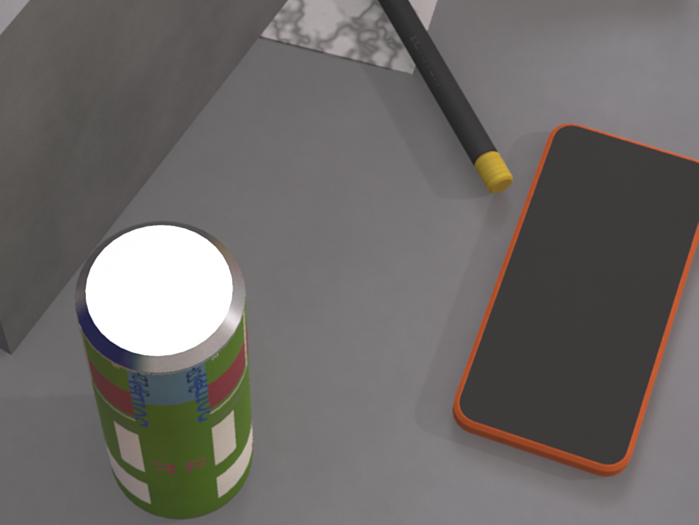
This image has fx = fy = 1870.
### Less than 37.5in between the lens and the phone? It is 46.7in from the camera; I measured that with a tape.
no

